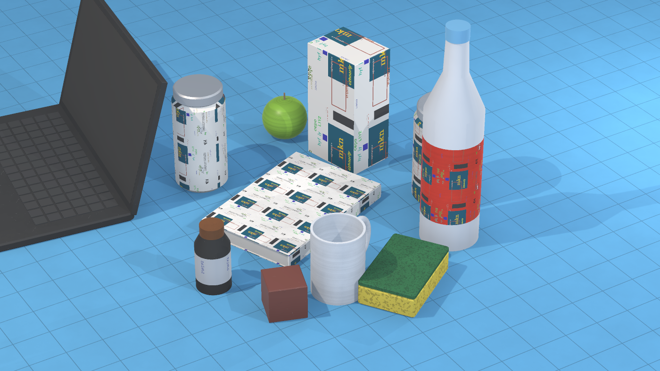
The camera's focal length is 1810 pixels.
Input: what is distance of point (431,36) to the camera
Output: 276 centimetres
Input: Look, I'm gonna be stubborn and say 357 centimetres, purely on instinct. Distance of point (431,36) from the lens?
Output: 276 centimetres
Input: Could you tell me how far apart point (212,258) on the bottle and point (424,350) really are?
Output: 28 centimetres
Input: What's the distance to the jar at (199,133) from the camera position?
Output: 234 centimetres
